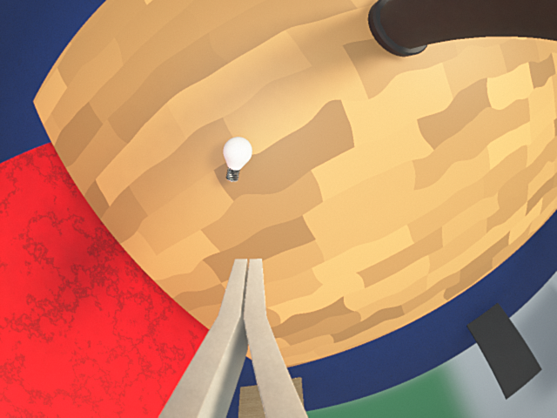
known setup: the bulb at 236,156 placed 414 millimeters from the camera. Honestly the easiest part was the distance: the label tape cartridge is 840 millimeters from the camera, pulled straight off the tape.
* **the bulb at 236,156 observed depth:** 414 millimeters
